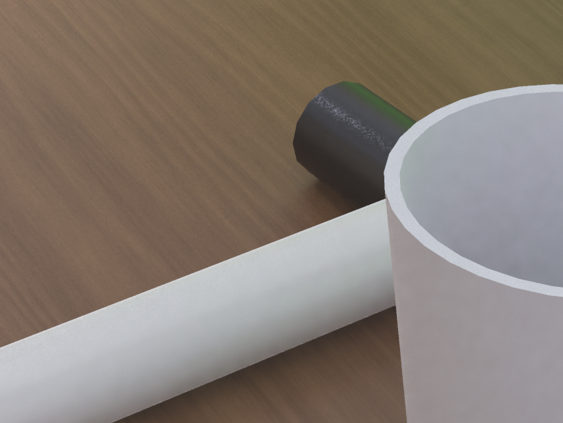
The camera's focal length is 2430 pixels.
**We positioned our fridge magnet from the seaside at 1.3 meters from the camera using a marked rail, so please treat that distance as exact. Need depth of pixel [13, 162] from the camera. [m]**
around 0.651 meters

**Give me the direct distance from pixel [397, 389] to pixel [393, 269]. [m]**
around 0.103 meters

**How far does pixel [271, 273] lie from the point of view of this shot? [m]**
around 0.565 meters

